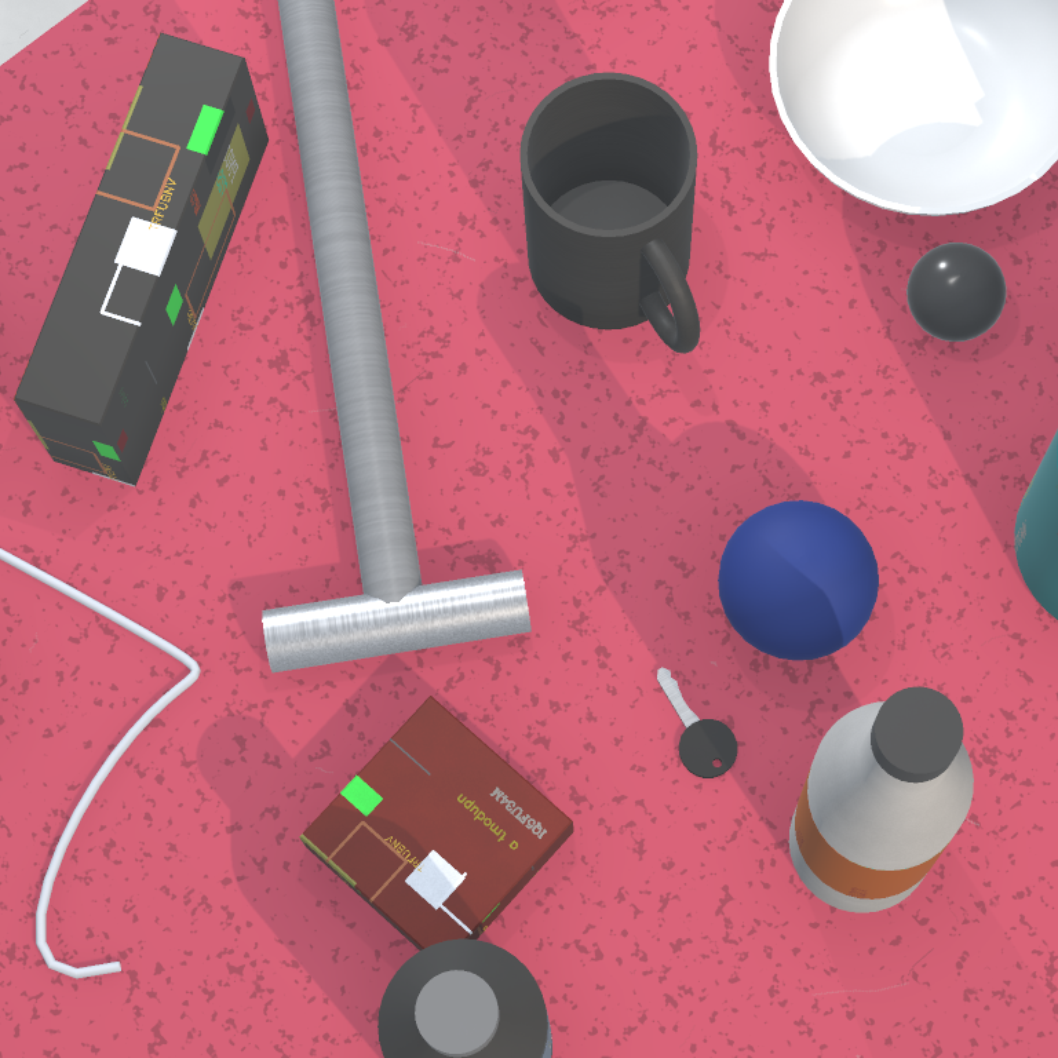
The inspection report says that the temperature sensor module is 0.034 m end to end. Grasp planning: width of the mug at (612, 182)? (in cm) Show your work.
Distance from the camera ≈ 114.6 cm
Edge pixels: (525, 214), (691, 212)
Span in pixels = √((691 - 525)² + (214 - 212)²) = 166 px
Focal length ≈ 2810 px
Real span = distance from the camera · span in pixels / focal length = 114.6 · 166 / 2810 = 6.8 cm
